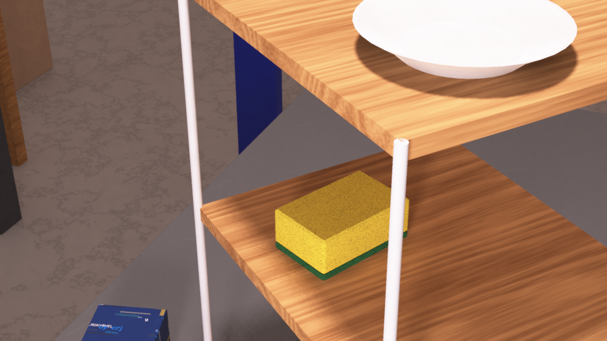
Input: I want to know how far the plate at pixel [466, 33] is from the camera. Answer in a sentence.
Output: In camera coordinates, the plate at pixel [466, 33] has a depth of 64.4 centimetres.
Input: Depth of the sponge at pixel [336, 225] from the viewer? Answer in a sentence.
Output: The sponge at pixel [336, 225] has a depth from the camera of 77.6 centimetres.
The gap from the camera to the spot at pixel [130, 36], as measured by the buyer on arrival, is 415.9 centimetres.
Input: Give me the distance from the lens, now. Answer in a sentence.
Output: Measured from the camera, the spot at pixel [130, 36] is 415.9 centimetres away.
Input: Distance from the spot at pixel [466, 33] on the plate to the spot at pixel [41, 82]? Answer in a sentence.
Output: Taking depth into account, the spot at pixel [466, 33] on the plate and the spot at pixel [41, 82] are 334.4 centimetres apart.
